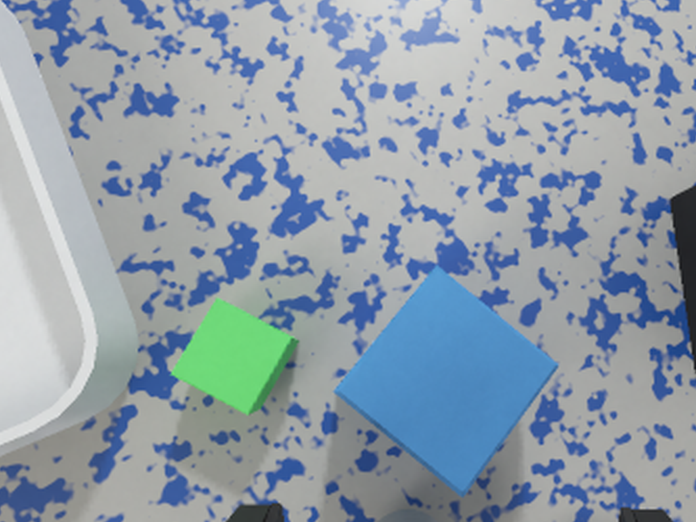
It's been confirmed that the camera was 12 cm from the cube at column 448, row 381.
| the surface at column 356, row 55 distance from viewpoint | 16.5 cm |
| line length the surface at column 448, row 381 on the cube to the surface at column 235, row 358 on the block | 4.5 cm |
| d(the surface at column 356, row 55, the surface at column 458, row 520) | 12 cm |
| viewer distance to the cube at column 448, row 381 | 12 cm |
